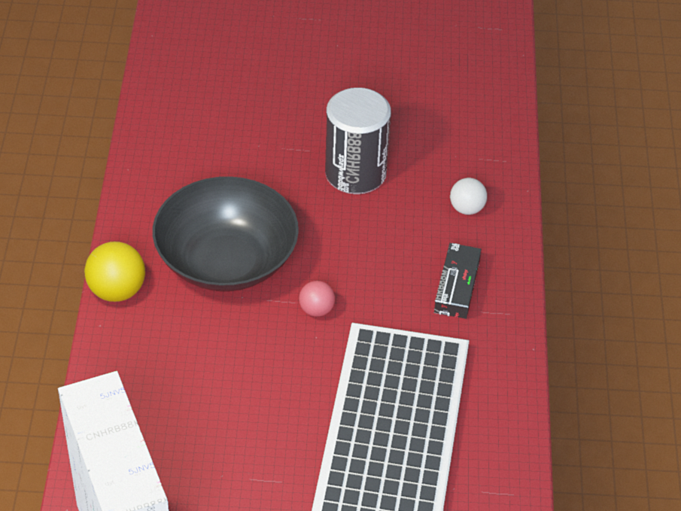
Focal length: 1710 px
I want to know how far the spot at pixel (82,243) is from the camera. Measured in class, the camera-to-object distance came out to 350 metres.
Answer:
350 metres can't be right. It looks like about 2.8 metres.
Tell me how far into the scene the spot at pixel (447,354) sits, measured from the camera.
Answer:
About 1.87 metres.
